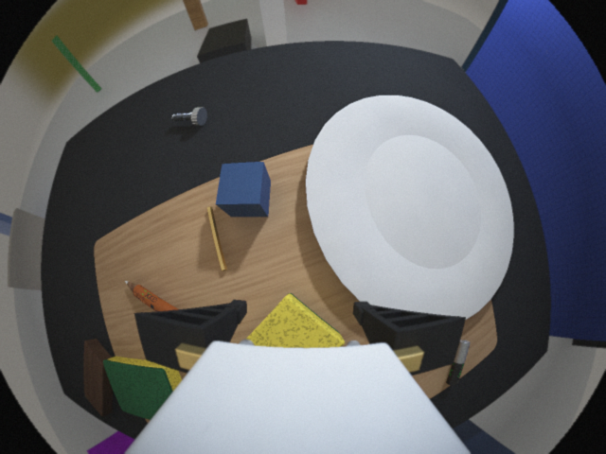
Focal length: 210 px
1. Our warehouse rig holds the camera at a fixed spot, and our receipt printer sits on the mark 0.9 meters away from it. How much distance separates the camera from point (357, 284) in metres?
0.159 meters
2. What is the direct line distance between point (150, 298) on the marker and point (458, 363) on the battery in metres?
0.32 meters
